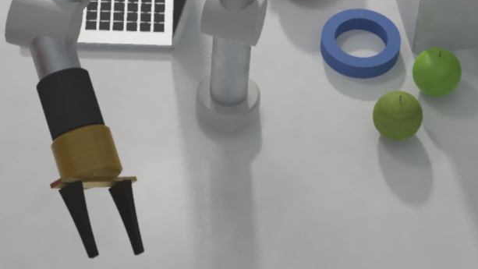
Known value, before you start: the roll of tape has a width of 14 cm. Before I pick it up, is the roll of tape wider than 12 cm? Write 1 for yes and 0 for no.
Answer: 1
